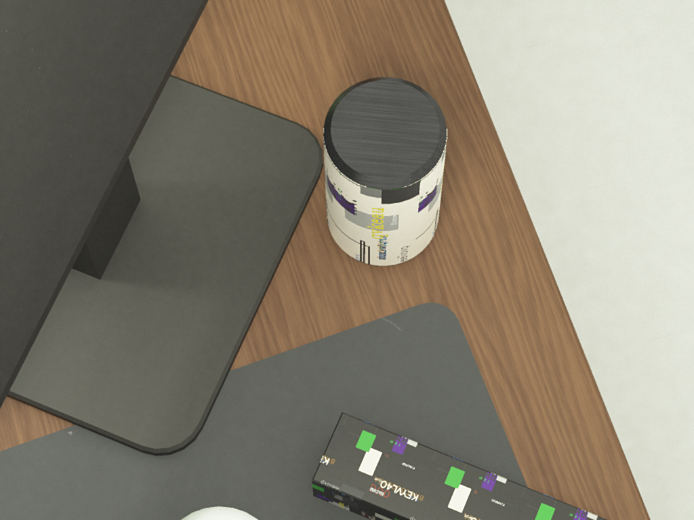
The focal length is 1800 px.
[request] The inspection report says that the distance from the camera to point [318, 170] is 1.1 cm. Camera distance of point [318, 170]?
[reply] It looks closer to 1.069 meters, so I'd double-check that 1.1 cm.
